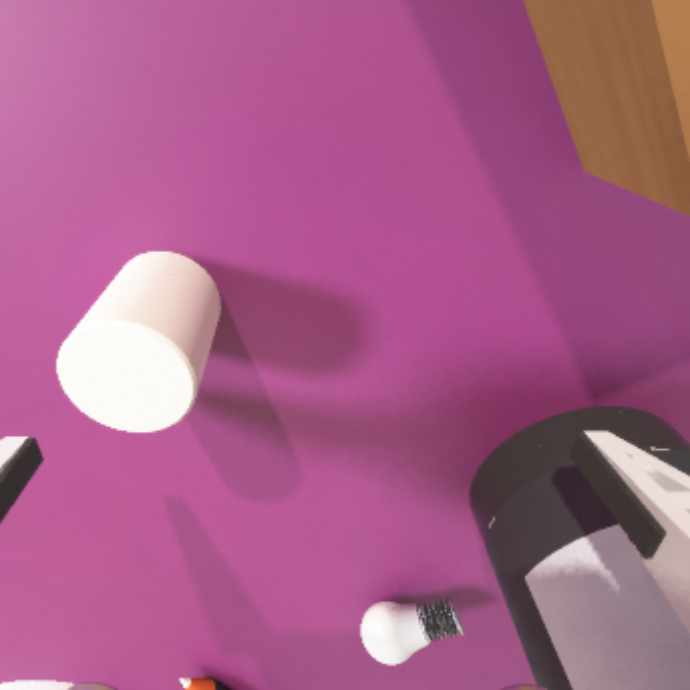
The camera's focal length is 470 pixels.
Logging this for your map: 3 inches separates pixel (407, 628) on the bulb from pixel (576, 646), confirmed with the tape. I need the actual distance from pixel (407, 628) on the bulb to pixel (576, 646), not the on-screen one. 3 inches
